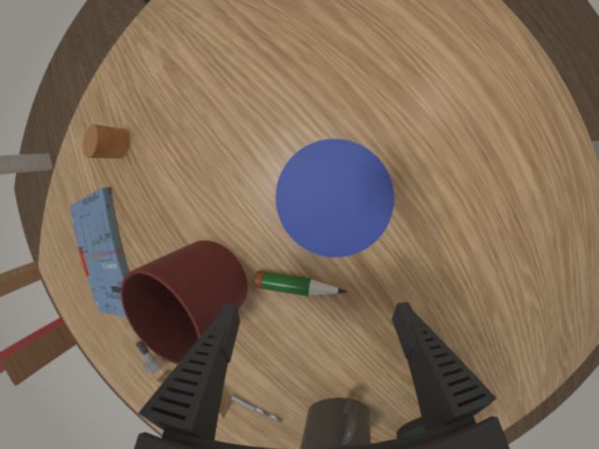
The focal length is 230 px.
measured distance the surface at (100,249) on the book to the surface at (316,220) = 32 centimeters
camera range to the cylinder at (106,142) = 19.4 centimeters
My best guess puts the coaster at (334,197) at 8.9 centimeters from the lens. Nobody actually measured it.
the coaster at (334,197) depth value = 19.7 centimeters
